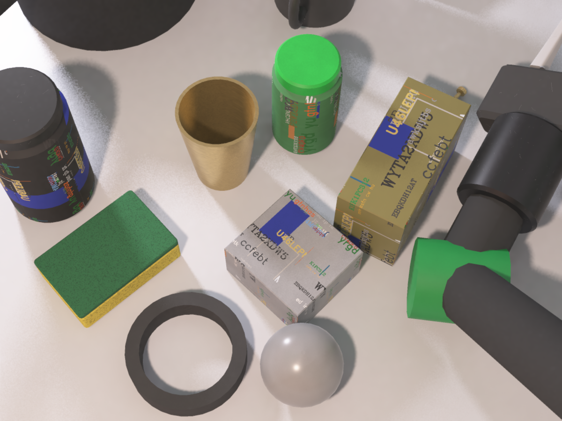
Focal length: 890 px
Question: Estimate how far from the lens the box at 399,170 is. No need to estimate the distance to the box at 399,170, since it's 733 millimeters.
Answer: 733 millimeters

